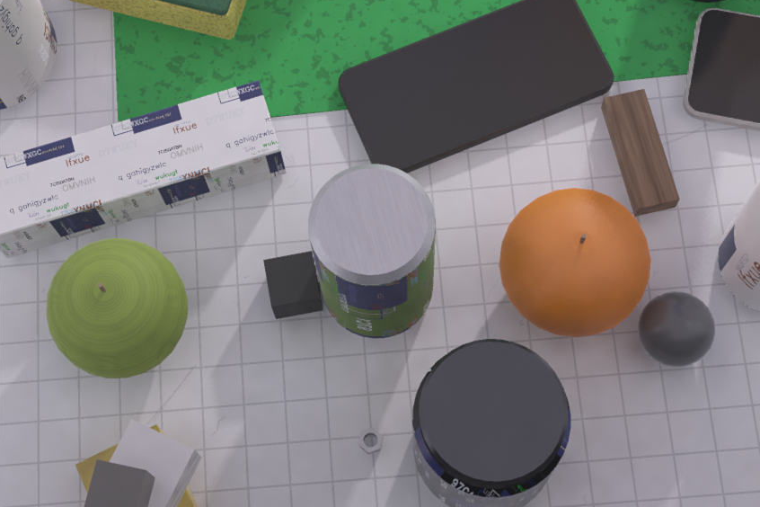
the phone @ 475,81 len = 0.159 m
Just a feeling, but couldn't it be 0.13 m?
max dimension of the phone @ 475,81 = 0.159 m
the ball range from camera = 0.78 m
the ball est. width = 0.042 m
